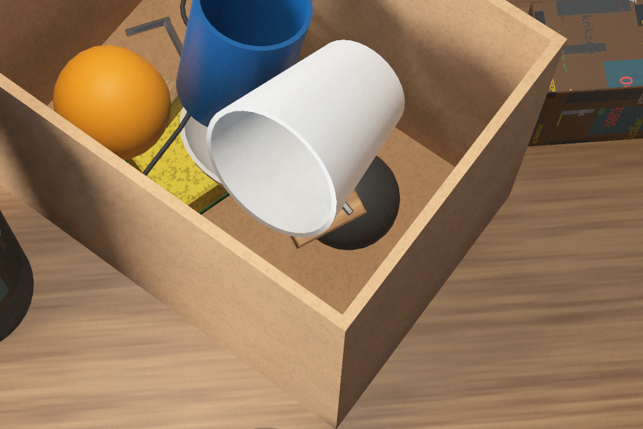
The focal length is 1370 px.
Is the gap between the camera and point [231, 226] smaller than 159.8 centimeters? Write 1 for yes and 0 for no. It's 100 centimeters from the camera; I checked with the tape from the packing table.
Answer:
1
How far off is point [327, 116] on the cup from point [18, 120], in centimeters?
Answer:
approximately 18.9 centimeters
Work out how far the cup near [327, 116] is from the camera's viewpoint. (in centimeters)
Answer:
approximately 76.8 centimeters
